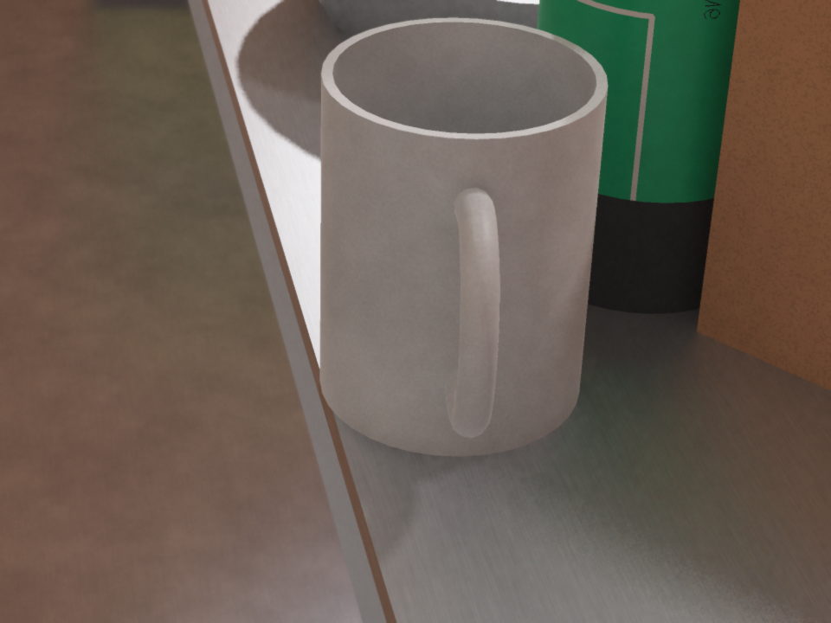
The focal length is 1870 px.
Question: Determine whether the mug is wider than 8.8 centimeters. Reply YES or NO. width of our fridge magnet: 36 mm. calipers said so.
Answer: NO

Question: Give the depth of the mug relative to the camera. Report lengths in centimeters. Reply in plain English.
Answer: Approximately 48 centimeters.

